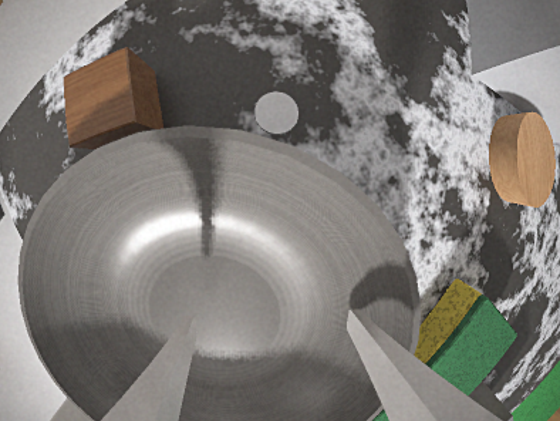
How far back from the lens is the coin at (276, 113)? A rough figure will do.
roughly 11 cm
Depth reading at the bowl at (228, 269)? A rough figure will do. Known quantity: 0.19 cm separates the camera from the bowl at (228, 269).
Roughly 11 cm. The 0.19 cm figure must have the wrong number or unit.
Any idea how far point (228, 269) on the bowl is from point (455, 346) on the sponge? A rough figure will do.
roughly 13 cm
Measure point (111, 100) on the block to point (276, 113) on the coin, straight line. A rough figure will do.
roughly 7 cm
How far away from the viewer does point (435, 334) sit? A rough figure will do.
roughly 12 cm
